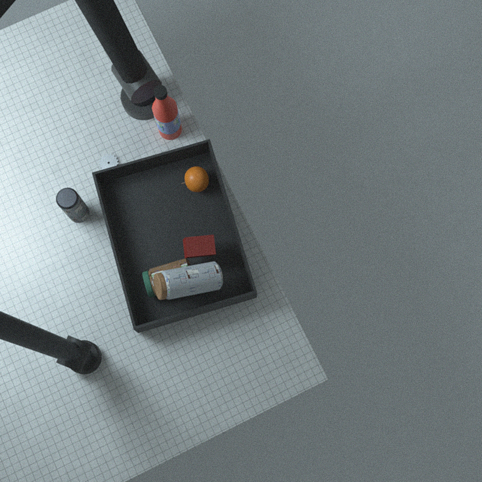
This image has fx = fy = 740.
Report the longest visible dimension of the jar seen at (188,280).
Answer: Somewhere around 0.16 meters.
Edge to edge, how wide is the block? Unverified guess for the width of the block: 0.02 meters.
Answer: roughly 0.05 meters
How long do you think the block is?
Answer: 0.07 meters end to end.
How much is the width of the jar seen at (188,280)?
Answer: Just about 0.06 meters.
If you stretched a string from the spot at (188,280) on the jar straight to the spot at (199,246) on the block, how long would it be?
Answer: Around 0.1 meters, point to point.
